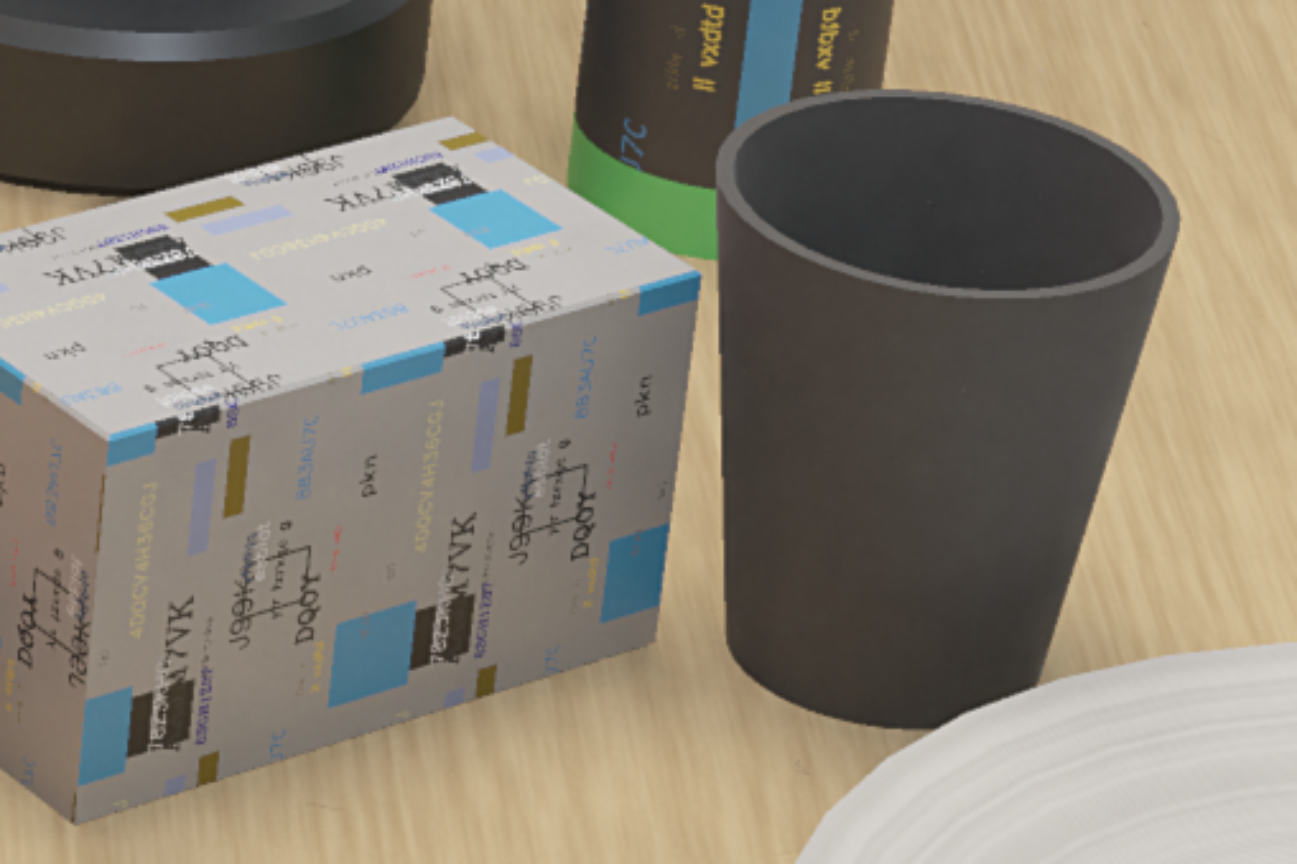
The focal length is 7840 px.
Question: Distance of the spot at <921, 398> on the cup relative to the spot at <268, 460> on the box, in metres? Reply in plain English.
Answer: Straight line: 0.11 m.

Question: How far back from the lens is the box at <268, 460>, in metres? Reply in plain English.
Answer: Around 1.29 m.

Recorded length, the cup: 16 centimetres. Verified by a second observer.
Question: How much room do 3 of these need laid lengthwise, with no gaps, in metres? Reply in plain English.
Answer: Going by the figure you gave, it's 0.48 m.

